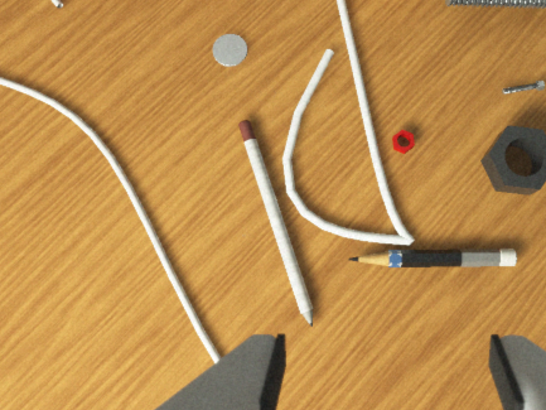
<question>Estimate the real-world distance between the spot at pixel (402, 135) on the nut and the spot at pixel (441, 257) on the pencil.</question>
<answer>3.2 inches</answer>
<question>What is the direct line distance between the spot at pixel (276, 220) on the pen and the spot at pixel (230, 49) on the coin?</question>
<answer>4.6 inches</answer>
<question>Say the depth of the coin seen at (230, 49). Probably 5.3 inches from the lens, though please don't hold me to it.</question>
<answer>14.7 inches</answer>
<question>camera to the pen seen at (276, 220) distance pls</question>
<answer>13.7 inches</answer>
